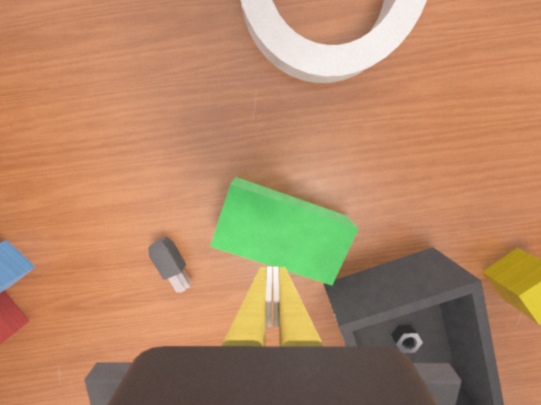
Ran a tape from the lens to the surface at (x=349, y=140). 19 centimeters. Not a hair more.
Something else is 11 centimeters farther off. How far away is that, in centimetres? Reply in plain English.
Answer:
It works out to 30 centimeters.
